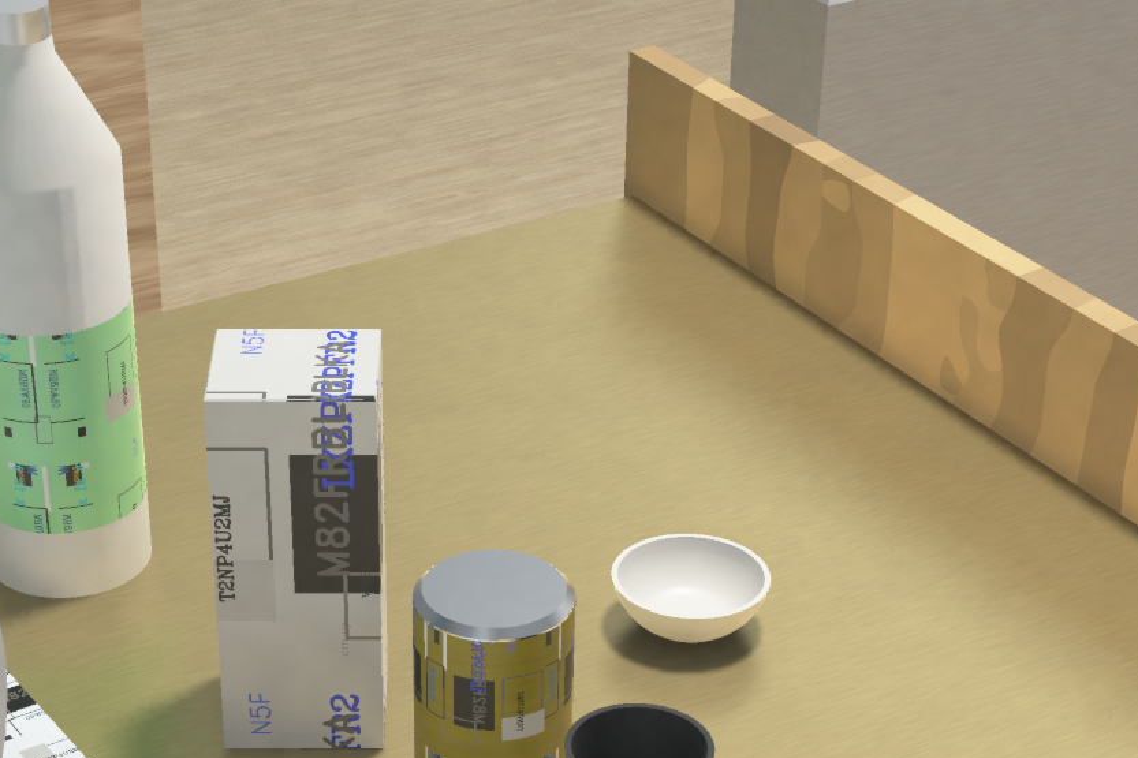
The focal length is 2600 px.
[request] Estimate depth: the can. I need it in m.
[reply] 1.161 metres
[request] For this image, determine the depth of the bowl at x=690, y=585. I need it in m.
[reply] 1.368 metres
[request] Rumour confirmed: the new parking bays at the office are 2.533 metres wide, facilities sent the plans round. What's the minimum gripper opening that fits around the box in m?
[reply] 0.079 metres
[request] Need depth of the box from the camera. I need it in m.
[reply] 1.194 metres
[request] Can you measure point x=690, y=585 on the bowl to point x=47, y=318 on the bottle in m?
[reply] 0.362 metres
